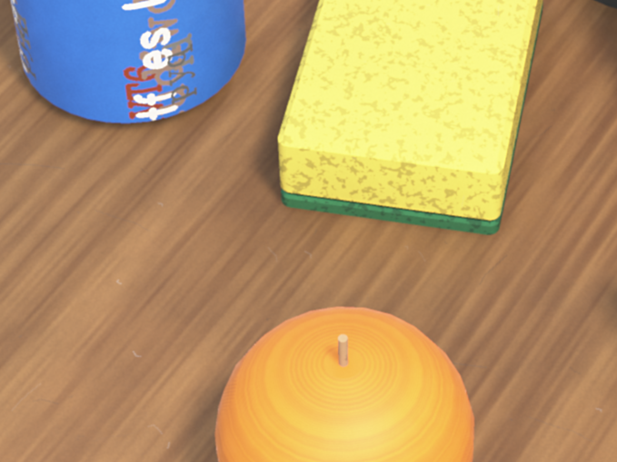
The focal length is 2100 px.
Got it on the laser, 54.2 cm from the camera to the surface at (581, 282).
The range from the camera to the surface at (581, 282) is 54.2 cm.
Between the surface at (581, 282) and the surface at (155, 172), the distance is 12 cm.
